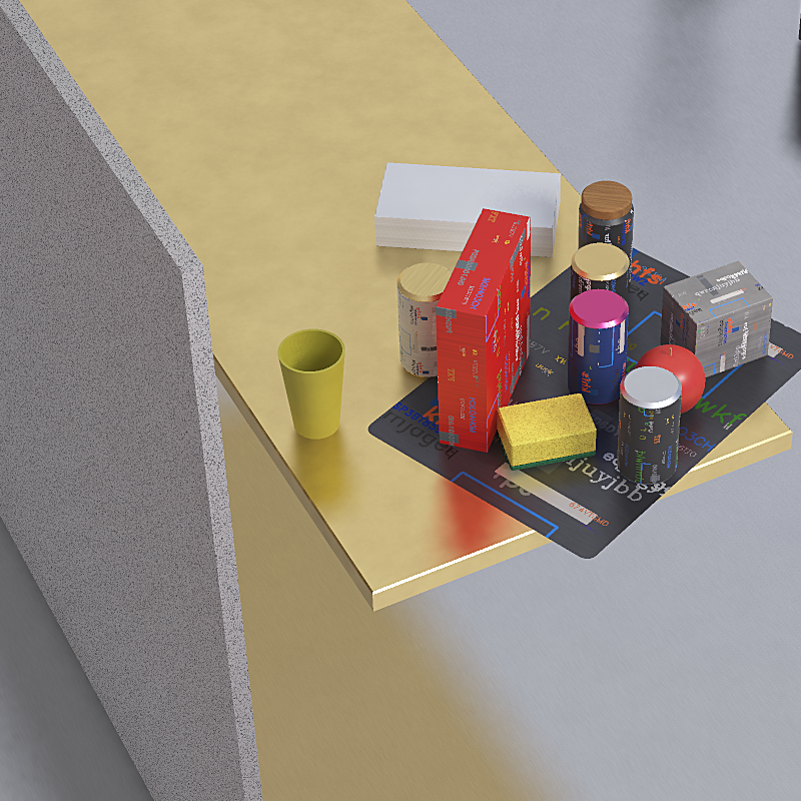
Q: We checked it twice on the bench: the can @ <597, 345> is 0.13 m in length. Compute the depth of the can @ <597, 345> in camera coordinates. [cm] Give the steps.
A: Physical span = 13.0 cm (from the question)
Edges: (596, 404), (599, 290)
Apparent span = √((599 - 596)² + (404 - 290)²) = 114 px
Focal length ≈ 2460 px
Depth = focal length · physical span / apparent span = 2460 · 13.0 / 114 = 280.5 cm
